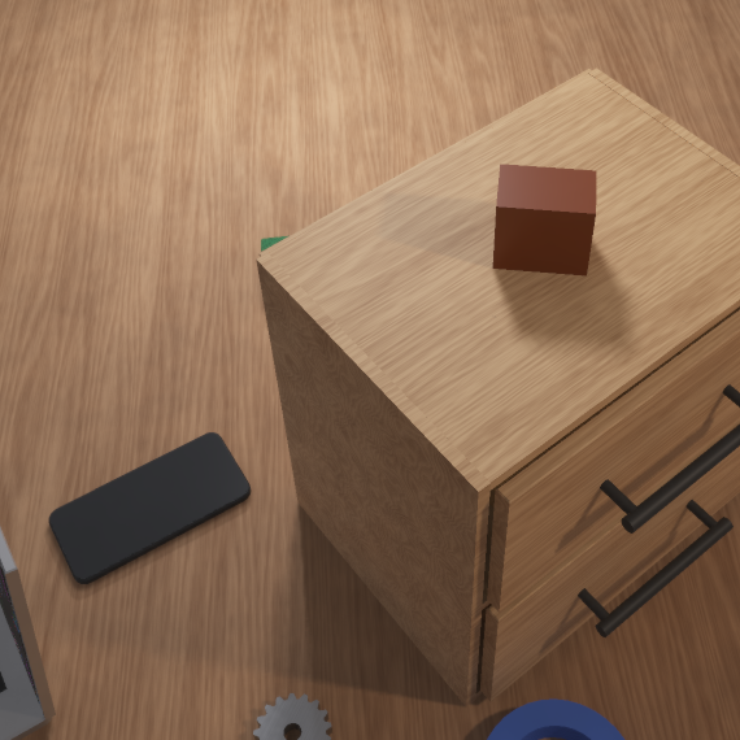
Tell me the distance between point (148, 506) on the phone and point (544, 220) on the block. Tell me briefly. Estimated: 0.472 m.
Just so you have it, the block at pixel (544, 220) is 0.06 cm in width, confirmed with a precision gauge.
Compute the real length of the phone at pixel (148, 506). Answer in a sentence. It's about 0.159 m long.
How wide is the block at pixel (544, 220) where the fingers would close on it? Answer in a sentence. About 0.06 m, going by the photo. Is 0.06 cm a typo?
